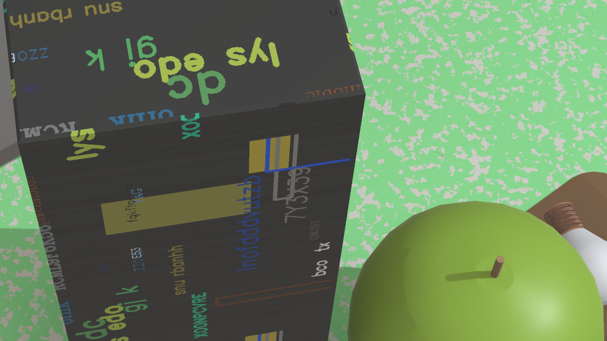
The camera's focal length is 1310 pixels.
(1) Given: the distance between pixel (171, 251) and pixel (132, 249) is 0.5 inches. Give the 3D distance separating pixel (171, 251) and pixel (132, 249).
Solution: 0.5 inches
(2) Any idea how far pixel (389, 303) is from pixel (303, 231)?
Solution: 4.1 inches
